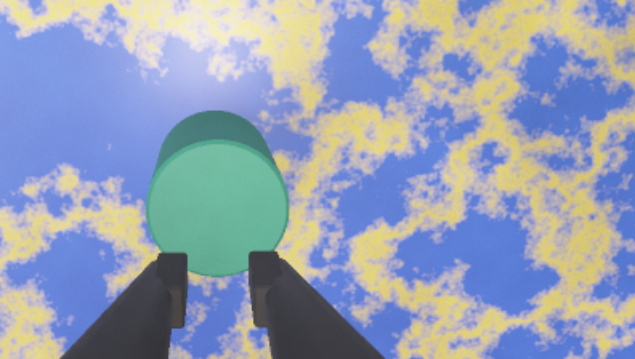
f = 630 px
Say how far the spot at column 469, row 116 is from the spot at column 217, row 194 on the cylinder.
5.3 in
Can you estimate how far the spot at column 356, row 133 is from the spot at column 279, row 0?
2.7 in
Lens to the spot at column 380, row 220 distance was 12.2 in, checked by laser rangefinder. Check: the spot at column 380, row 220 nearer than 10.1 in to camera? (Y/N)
N
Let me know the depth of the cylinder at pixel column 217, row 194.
8.8 in
